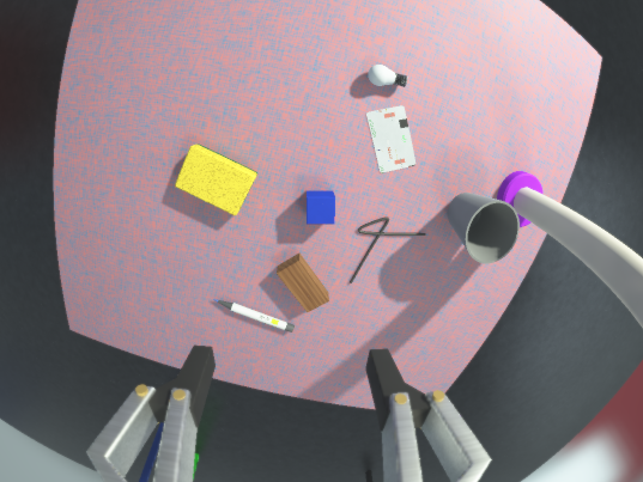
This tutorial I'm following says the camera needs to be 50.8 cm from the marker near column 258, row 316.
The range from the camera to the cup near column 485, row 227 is 43.2 cm.
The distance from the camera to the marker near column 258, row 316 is 48.9 cm.
